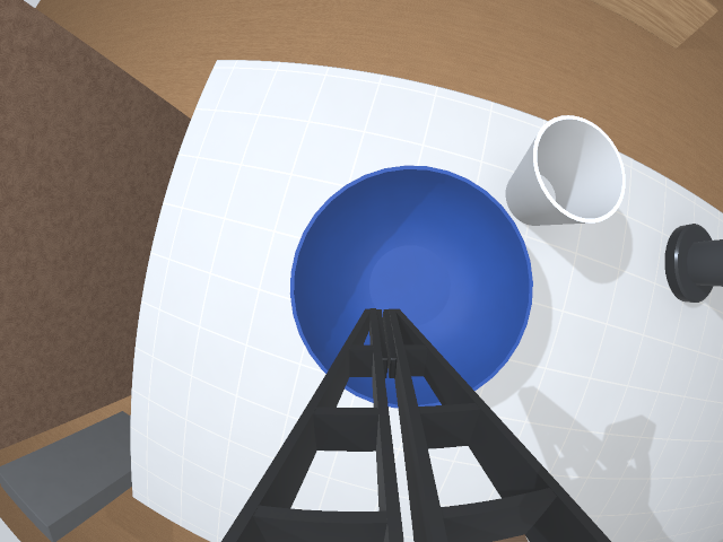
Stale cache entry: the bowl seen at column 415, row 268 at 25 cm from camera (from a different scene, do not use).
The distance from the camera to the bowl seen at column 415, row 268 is 30 cm.
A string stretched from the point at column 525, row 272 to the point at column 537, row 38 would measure 155 cm.
